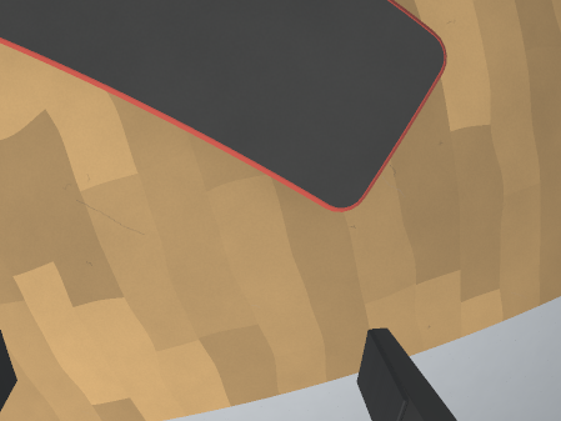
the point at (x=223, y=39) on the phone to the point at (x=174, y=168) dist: 1.8 inches
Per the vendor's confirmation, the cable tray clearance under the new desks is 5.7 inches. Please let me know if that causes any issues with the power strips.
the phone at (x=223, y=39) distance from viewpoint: 4.7 inches
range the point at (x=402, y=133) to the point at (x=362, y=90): 0.8 inches
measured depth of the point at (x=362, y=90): 5.1 inches
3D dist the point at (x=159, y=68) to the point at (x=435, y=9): 3.7 inches
